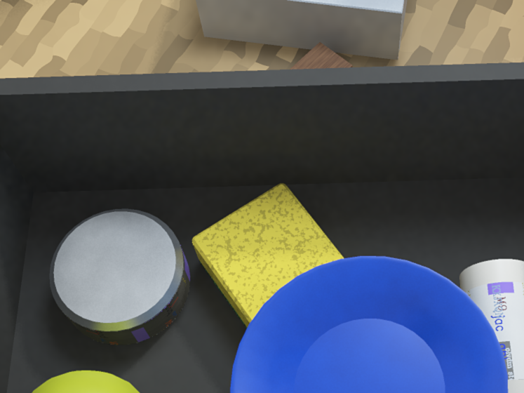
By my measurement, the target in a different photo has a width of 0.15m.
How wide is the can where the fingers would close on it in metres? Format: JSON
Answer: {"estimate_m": 0.083}
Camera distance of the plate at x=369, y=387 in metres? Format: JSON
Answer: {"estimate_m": 0.501}
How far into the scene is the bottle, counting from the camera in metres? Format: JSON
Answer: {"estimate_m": 0.501}
